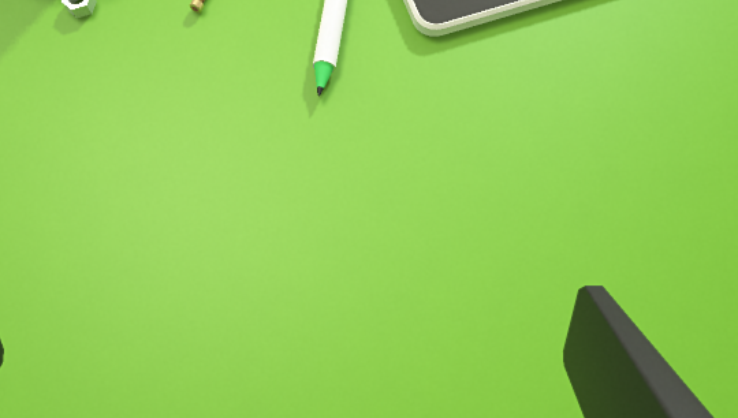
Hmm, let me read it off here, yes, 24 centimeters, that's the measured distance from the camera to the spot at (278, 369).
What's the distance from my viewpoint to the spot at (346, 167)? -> 27.1 centimeters
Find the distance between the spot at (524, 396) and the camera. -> 24 centimeters
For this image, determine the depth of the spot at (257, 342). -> 24.3 centimeters
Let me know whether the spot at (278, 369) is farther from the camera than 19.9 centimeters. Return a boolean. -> true
